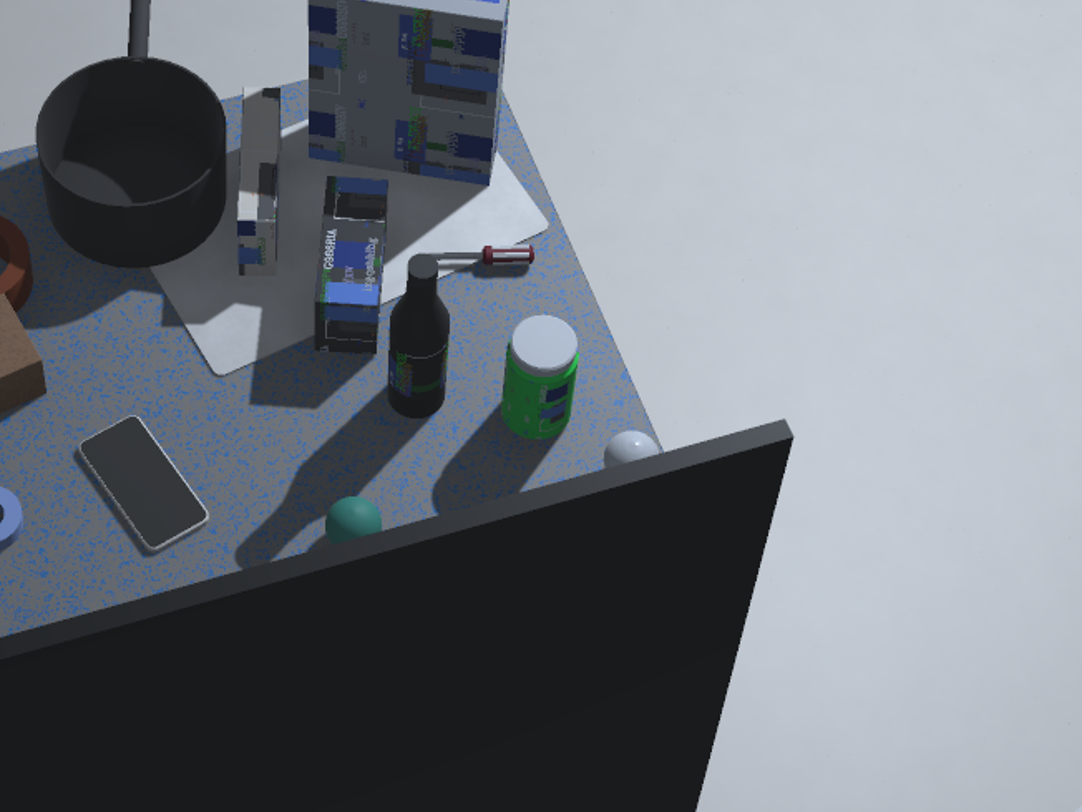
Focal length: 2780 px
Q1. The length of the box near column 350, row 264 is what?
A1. Roughly 0.18 m.

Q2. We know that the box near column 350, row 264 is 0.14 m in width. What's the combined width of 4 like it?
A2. That comes to 0.56 m.

